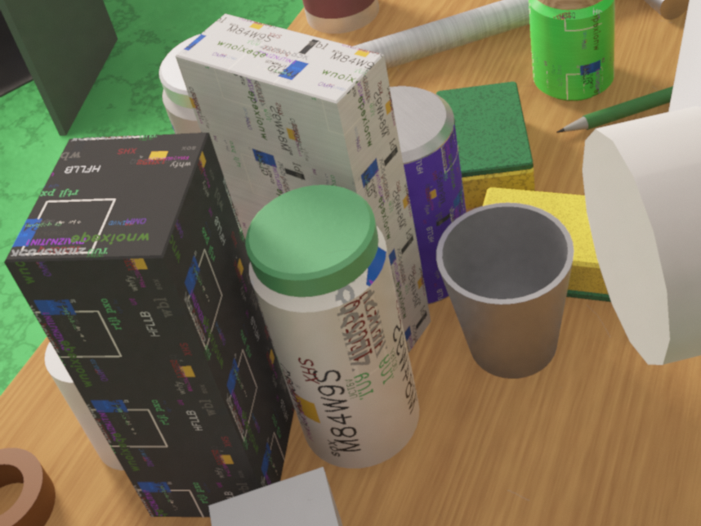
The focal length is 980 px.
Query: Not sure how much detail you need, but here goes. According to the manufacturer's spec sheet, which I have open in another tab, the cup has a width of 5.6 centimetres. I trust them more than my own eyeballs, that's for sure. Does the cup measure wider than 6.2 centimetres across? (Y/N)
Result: N
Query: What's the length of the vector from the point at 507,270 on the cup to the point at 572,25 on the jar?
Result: I get 17 centimetres.
